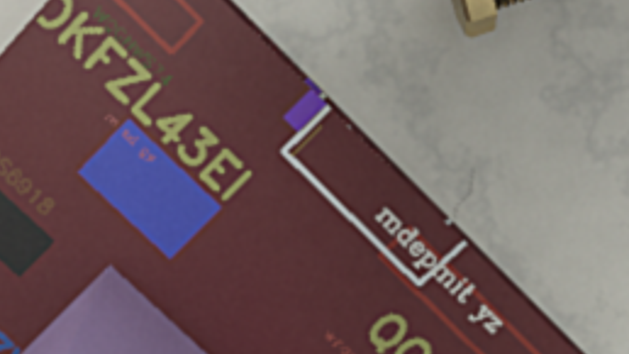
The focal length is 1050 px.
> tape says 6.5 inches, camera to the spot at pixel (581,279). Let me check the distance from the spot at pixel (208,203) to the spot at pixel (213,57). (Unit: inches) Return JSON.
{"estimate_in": 0.8}
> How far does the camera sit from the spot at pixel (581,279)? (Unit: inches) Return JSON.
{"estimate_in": 6.5}
